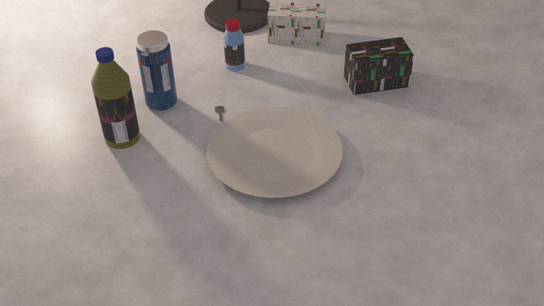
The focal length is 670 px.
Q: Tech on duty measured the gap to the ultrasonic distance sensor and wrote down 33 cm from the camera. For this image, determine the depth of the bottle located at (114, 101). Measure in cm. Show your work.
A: True span: about 6.6 cm
Edges: (95, 101), (132, 93)
Apparent span = sqrt((132 - 95)^2 + (101 - 93)^2) = 38 px
Depth = focal length * true span / apparent span = 670 * 6.6 / 38 = 116.4 cm
